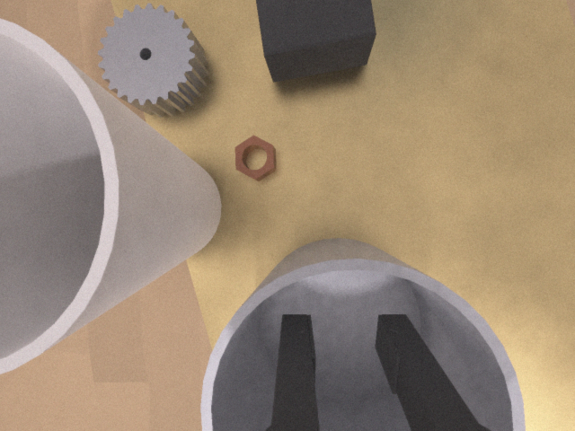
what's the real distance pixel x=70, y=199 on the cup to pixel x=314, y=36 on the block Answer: 5 in.
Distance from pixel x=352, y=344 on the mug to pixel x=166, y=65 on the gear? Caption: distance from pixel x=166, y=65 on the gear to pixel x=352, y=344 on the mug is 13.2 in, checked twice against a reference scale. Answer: 13.2 in.
